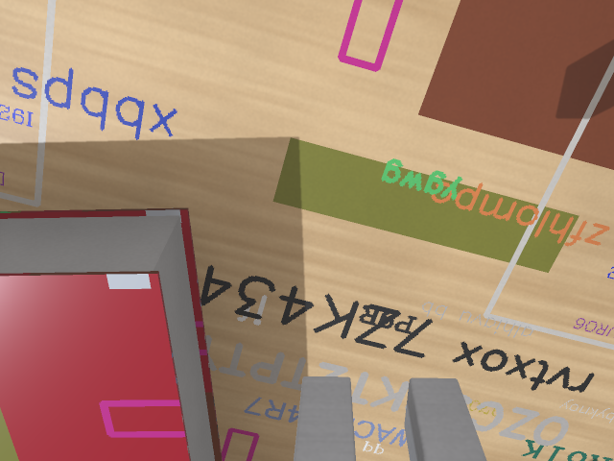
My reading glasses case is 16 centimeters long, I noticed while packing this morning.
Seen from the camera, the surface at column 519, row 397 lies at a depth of 16.5 centimeters.
